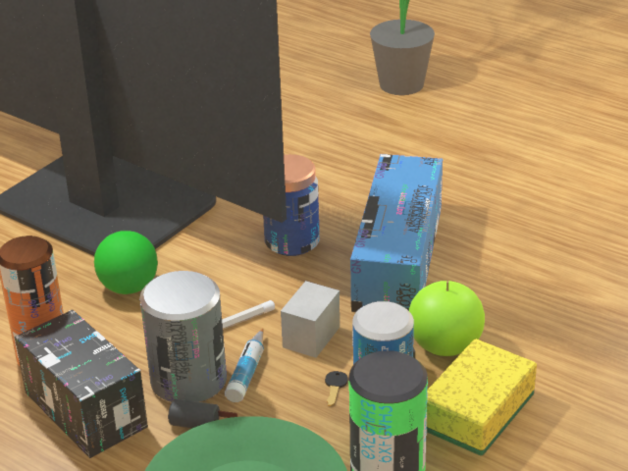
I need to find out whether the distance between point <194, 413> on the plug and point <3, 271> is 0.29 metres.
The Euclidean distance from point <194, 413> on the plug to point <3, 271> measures 0.22 metres.
